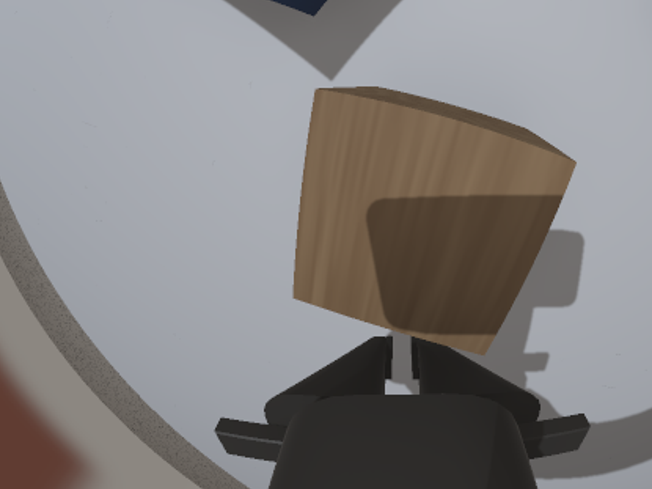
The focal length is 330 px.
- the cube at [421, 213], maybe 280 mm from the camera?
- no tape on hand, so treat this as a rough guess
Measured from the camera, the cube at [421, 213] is 66 mm away.
